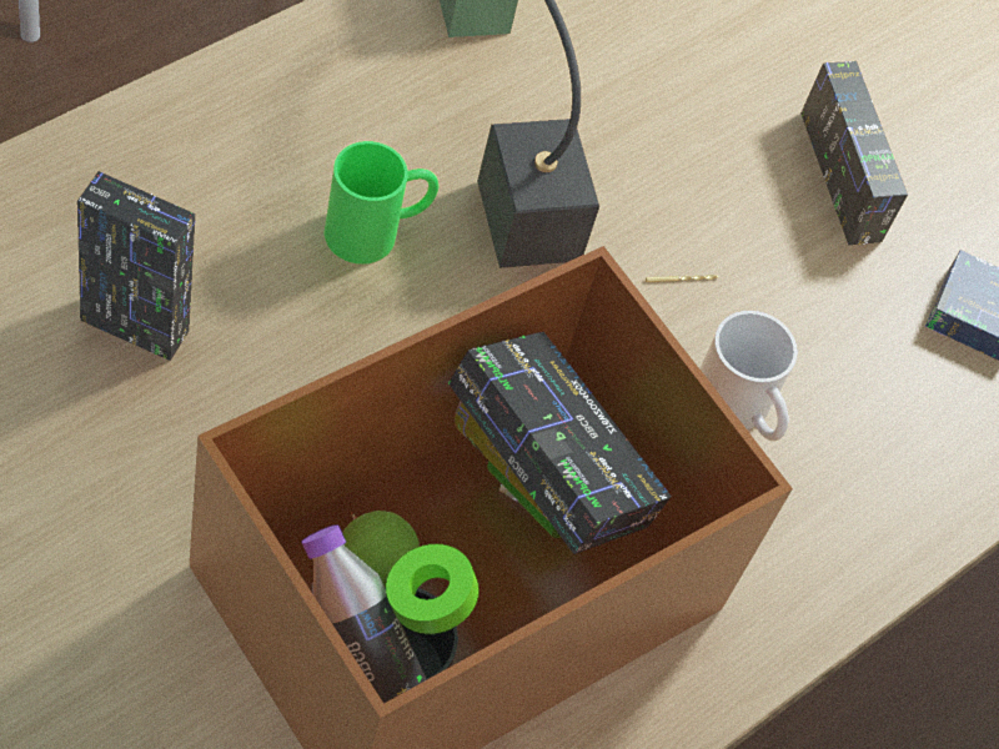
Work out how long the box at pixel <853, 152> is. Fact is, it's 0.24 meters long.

0.24 meters

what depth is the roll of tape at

1.95 meters

